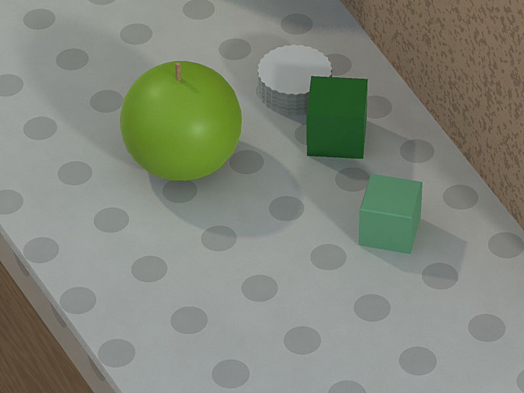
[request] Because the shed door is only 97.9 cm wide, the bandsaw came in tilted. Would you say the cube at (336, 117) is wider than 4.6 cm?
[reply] No.
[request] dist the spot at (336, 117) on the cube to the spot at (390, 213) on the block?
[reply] Approximately 7.1 cm.
